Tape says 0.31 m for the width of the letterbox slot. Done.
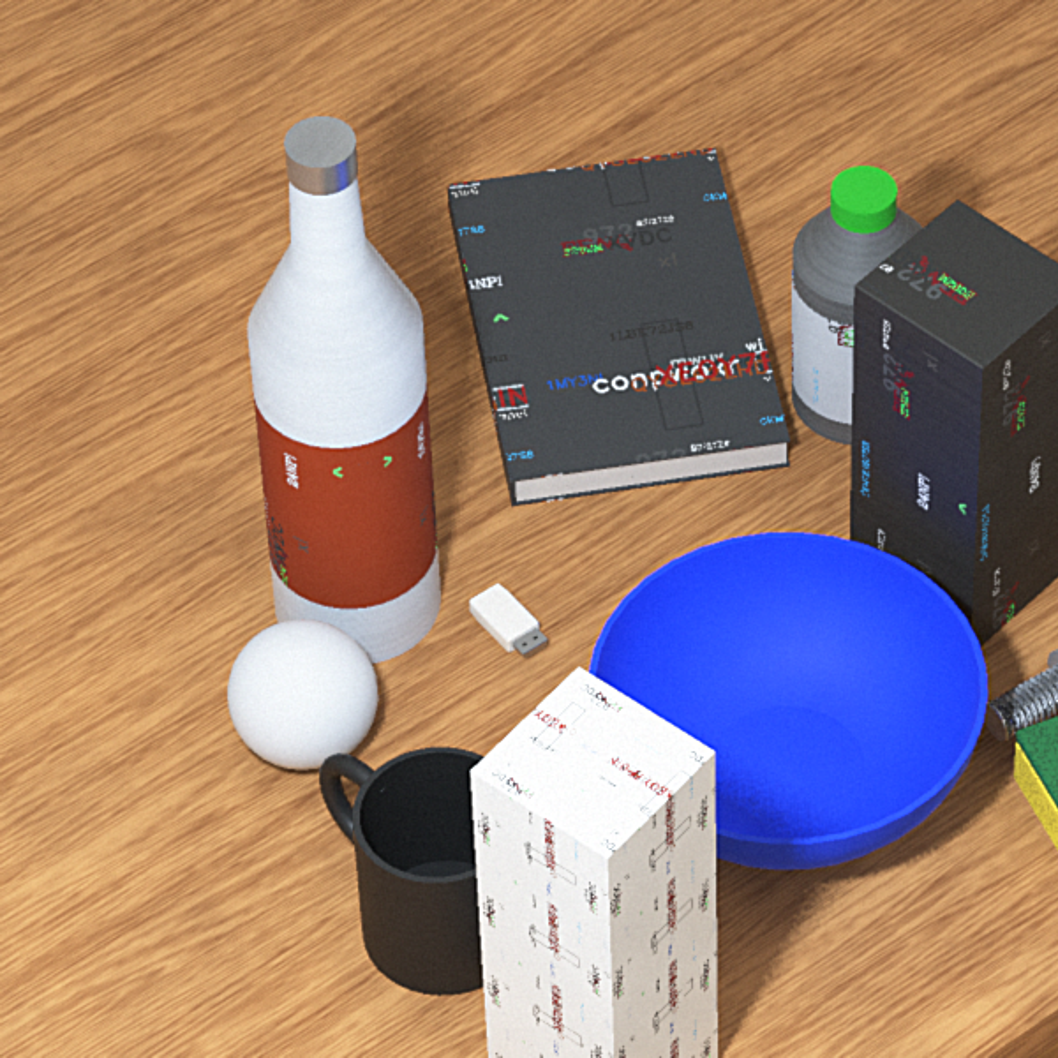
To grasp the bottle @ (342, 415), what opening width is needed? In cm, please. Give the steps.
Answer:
Depth ≈ 254.5 cm
Endpoints: (254, 396), (426, 383)
Apparent size = √((426 − 254)² + (396 − 383)²) = 172 px
Focal length ≈ 5870 px
True size = depth × apparent size ÷ focal length = 254.5 × 172 ÷ 5870 = 7.5 cm
